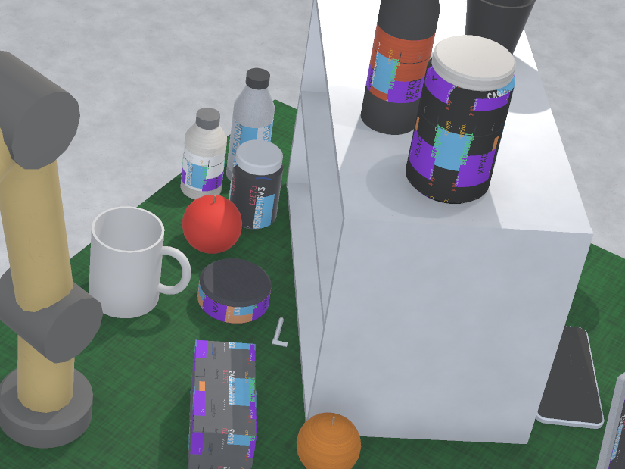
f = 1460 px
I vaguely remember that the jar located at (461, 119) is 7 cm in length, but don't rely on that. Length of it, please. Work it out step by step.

Depth ≈ 140.4 cm
Edge pixels: (439, 201), (480, 37)
Apparent span = √((480 − 439)² + (201 − 37)²) = 169 px
True span = depth × apparent span / focal length = 140.4 × 169 / 1460 = 16.3 cm
